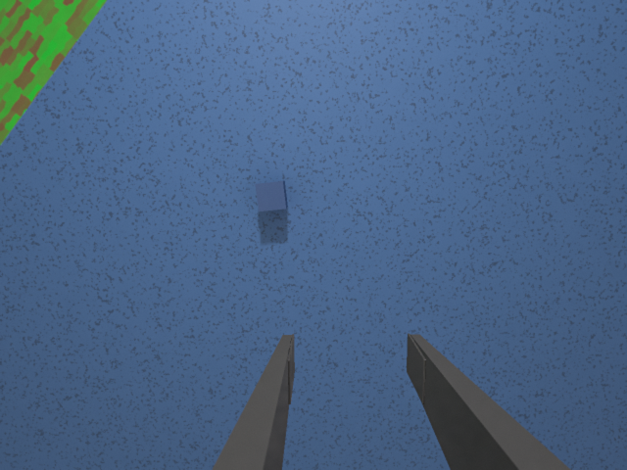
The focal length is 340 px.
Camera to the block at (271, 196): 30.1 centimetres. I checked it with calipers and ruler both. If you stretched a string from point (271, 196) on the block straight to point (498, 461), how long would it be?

25.4 centimetres

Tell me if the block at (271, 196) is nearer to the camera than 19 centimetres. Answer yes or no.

no

